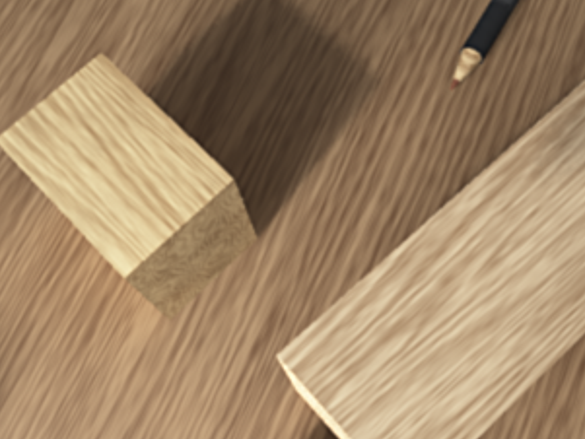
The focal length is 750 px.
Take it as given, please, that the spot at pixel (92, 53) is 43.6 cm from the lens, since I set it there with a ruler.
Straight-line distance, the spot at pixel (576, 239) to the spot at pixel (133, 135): 18.6 cm.
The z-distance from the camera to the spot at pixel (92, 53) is 43.6 cm.
